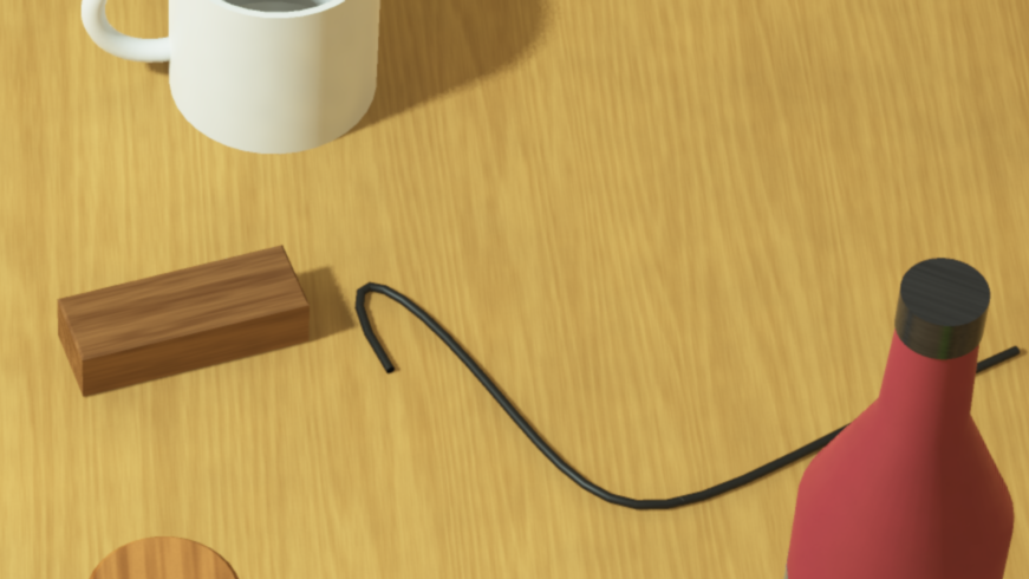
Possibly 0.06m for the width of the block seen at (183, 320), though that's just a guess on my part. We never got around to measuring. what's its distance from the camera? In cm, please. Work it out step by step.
True size ≈ 4.0 cm
Opposite edges: (171, 272), (195, 368)
Size in the image = √((195 − 171)² + (368 − 272)²) = 99 px
Focal length ≈ 4930 px
Depth = focal length × true size ÷ size in the image = 4930 × 4.0 ÷ 99 = 199.2 cm
